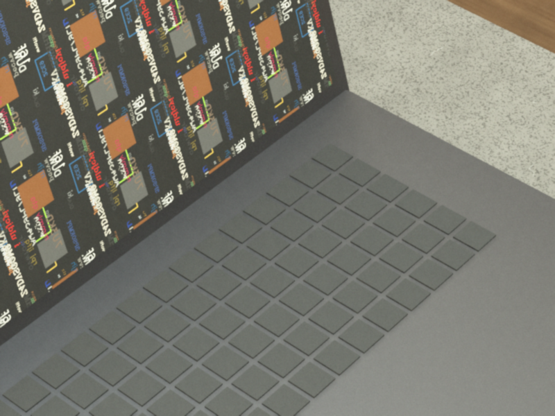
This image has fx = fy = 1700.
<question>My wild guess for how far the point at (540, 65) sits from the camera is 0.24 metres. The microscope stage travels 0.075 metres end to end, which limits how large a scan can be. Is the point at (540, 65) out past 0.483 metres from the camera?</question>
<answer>yes</answer>
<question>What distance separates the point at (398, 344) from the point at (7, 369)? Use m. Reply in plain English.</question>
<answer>A straight line from the point at (398, 344) to the point at (7, 369) would be 0.188 metres long.</answer>
